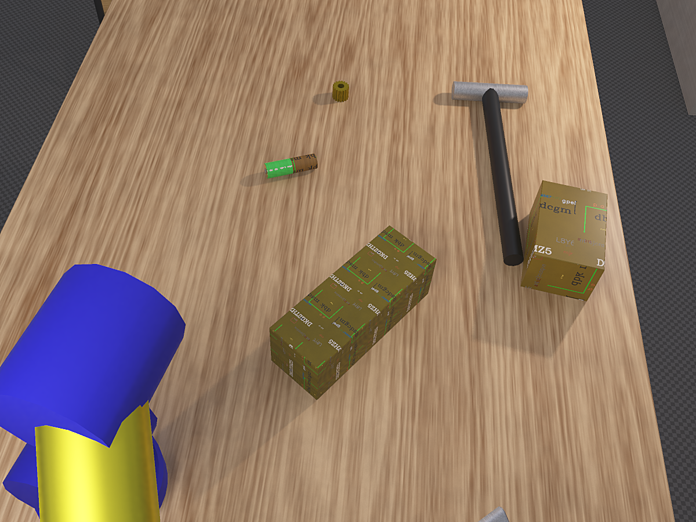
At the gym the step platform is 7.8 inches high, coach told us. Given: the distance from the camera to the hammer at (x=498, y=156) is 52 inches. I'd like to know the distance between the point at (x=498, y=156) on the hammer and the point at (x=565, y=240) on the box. ~9.8 inches
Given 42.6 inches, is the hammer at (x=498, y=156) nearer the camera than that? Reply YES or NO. NO
